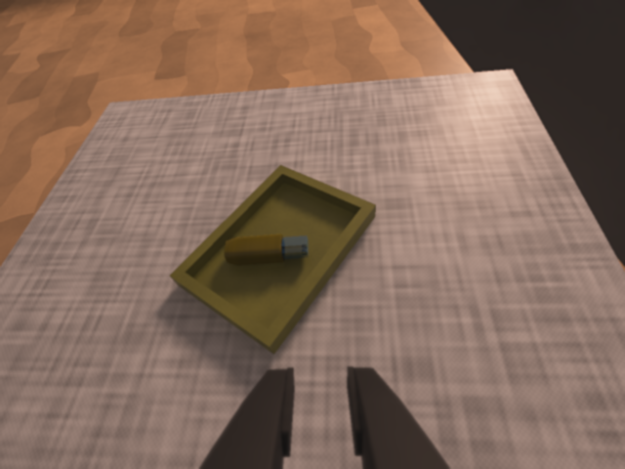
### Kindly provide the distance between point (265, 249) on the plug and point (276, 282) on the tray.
21 millimetres

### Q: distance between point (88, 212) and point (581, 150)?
1817 millimetres

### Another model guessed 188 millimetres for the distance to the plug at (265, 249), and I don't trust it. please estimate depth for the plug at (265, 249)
207 millimetres

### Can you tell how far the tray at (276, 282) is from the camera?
208 millimetres

